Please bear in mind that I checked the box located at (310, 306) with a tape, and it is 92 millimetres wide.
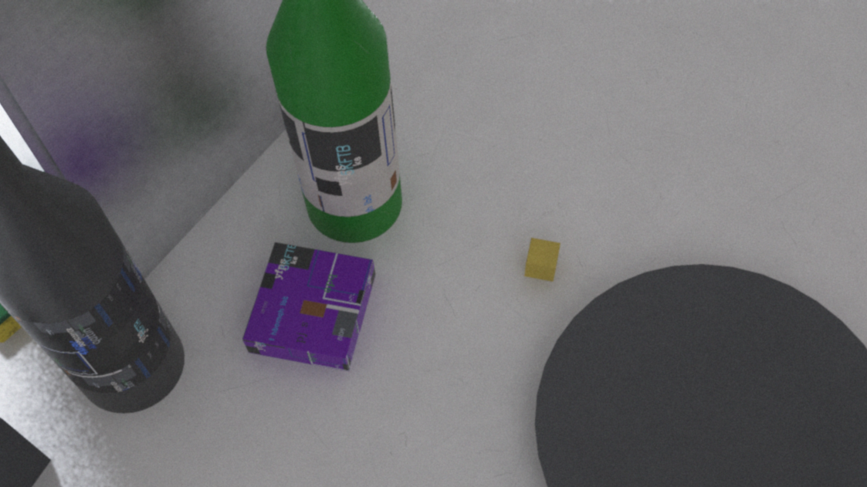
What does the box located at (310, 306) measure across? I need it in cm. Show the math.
True span = 9.2 cm (as stated)
There's nothing to calculate: the width is 9.2 cm.
